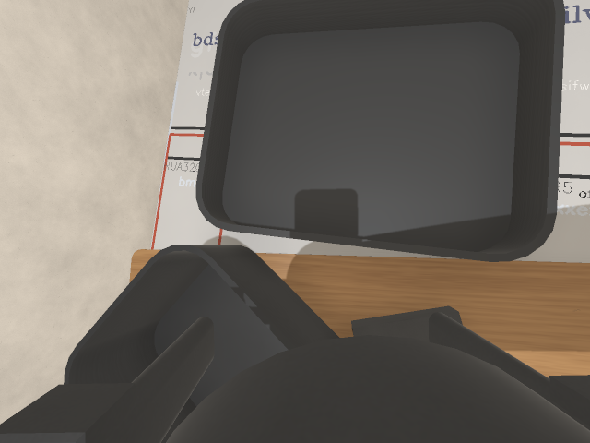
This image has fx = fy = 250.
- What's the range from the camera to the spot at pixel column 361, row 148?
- 23.6 centimetres.
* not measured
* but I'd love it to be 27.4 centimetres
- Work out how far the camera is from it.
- 23.6 centimetres.
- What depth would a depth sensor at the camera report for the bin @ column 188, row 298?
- 25.5 centimetres.
